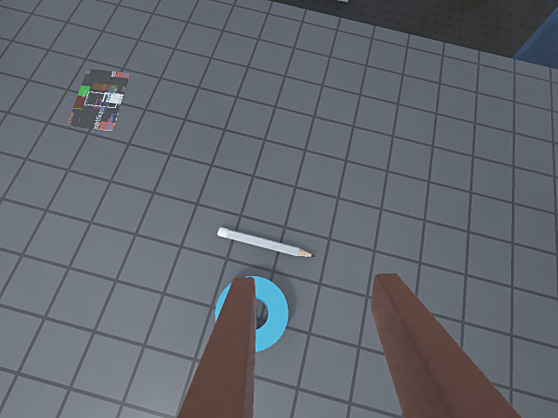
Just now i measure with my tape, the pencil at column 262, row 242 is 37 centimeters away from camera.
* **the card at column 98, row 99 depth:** 43.1 centimeters
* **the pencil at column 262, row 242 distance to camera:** 37 centimeters
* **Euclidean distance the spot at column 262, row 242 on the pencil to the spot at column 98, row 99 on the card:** 27.2 centimeters
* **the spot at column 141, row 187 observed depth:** 39.4 centimeters
